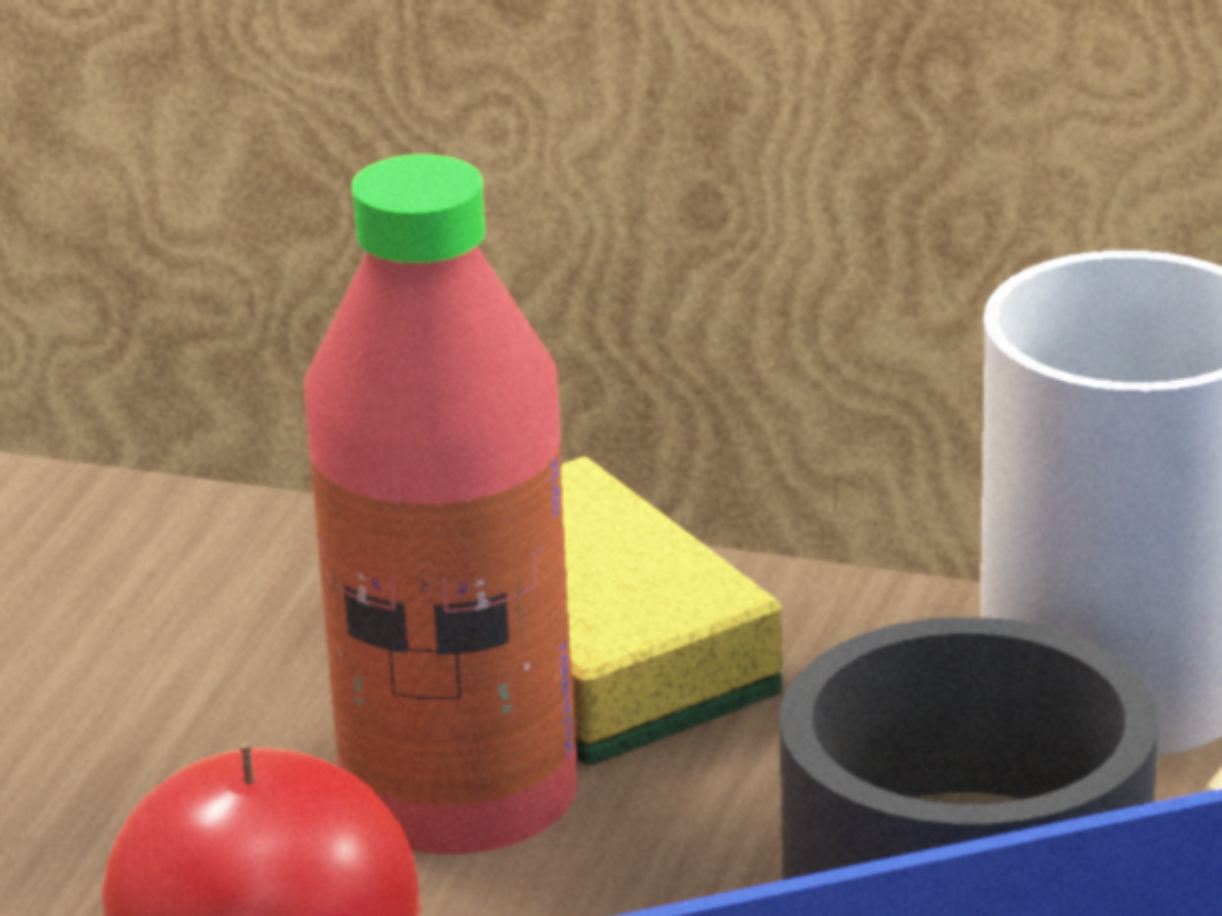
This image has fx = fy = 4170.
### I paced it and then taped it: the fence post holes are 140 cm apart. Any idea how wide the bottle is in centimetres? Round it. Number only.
6

